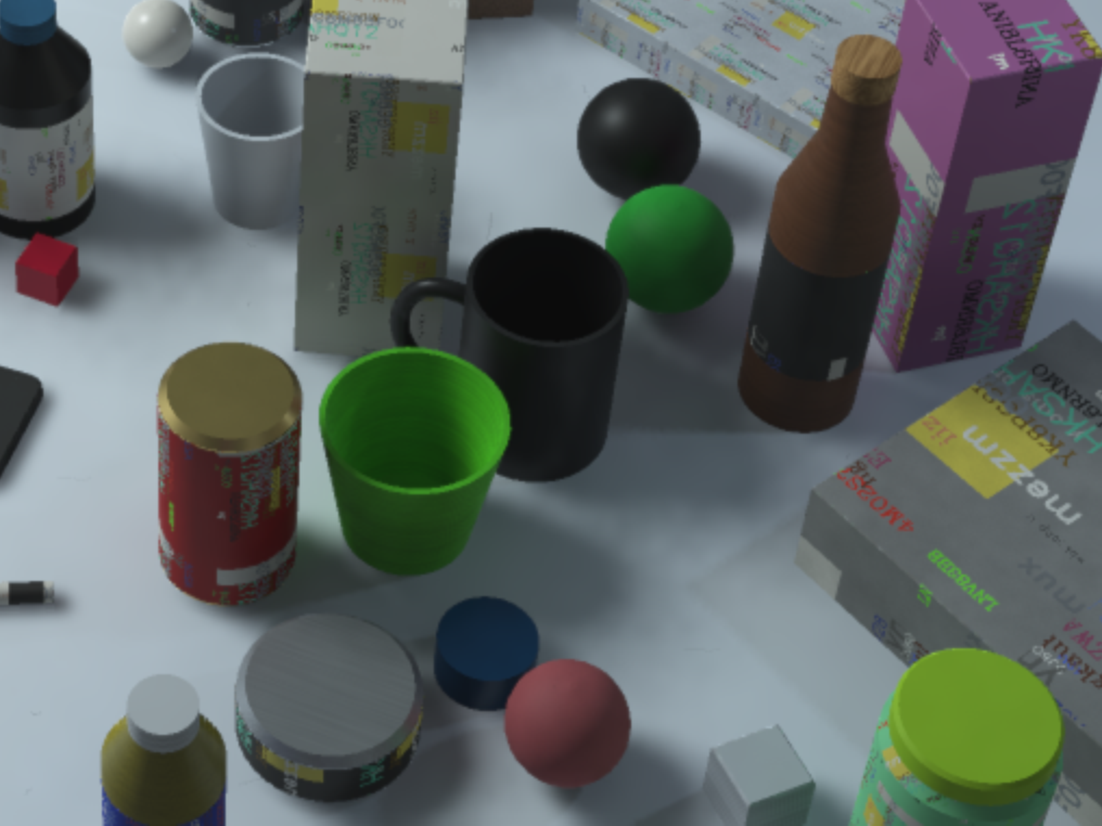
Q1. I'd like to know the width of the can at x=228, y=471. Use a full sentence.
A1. The can at x=228, y=471 measures 6.4 centimeters across.

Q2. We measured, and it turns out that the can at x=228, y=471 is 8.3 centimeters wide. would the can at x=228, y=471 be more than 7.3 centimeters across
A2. Yes.

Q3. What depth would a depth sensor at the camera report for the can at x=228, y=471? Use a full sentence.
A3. The camera sees the can at x=228, y=471 at a depth of 173.6 centimeters.

